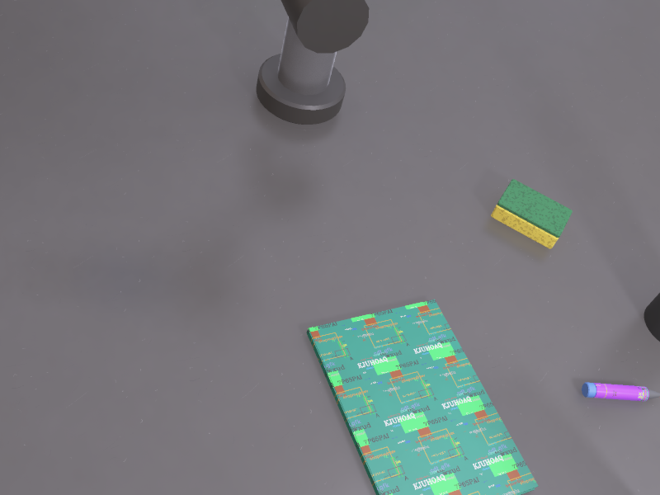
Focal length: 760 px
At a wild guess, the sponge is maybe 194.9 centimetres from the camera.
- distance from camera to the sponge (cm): 101.8
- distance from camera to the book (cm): 81.9
